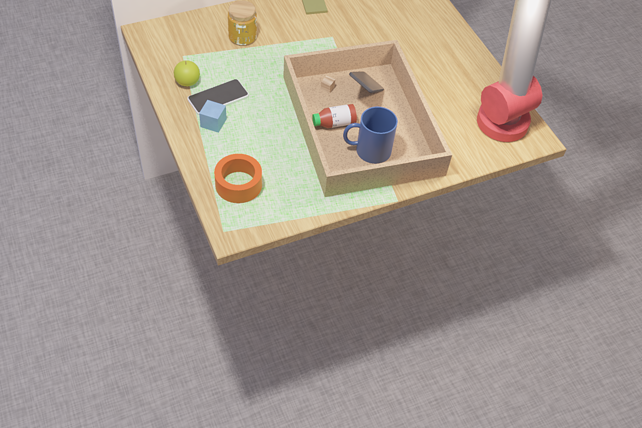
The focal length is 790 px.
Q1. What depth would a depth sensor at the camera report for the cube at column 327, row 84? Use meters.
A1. Around 2 m.

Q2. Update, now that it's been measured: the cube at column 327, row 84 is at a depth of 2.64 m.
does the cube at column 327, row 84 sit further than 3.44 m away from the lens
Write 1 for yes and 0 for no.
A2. 0

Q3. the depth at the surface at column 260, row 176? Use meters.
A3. Around 2.36 m.

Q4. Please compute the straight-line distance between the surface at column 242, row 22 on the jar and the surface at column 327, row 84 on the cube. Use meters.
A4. Around 0.37 m.

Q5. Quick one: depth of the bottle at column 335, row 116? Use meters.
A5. Around 2.52 m.

